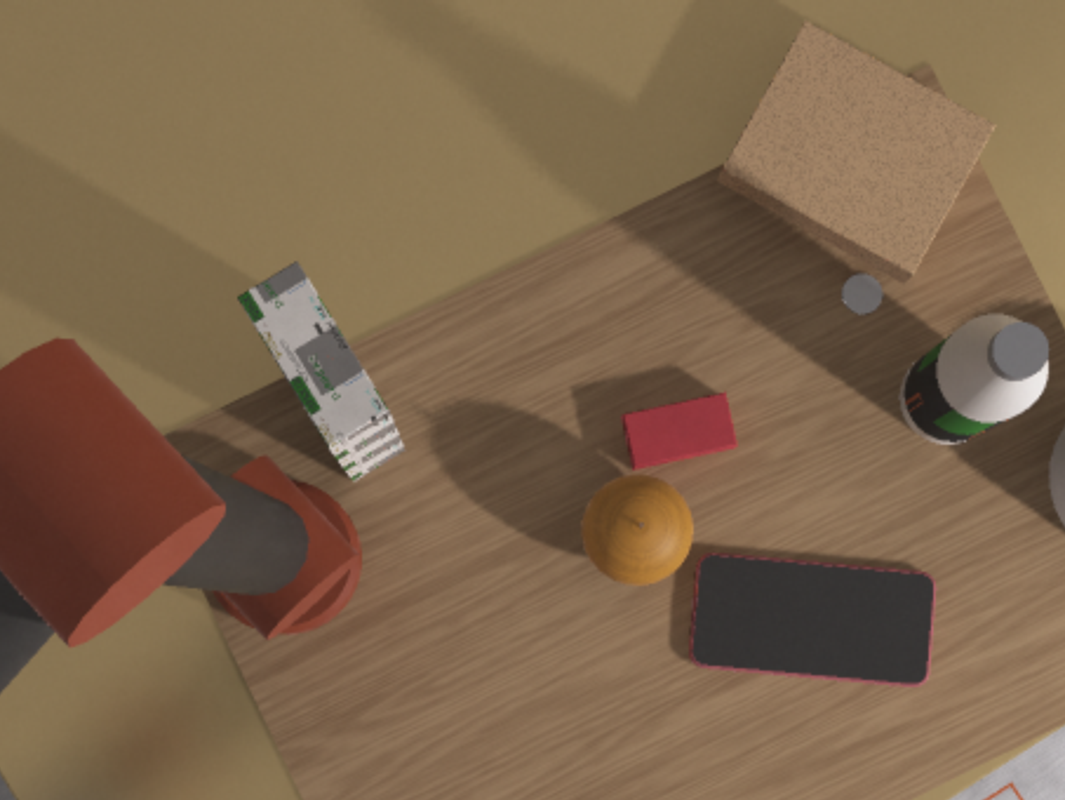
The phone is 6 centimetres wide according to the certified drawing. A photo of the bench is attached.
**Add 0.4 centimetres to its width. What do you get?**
6.4 centimetres

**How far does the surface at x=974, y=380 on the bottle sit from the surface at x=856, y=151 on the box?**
around 17.3 centimetres

